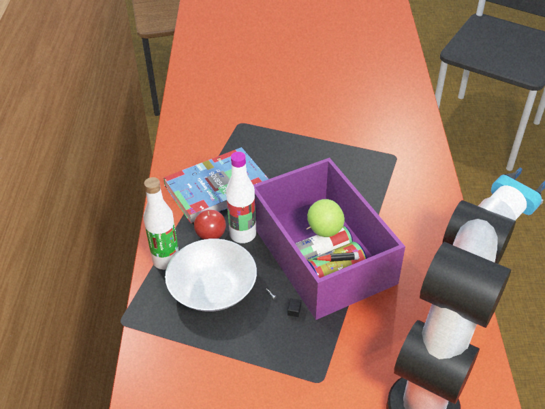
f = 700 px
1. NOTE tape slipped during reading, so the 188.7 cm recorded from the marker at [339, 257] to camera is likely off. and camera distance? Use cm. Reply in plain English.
It's 143.1cm away.
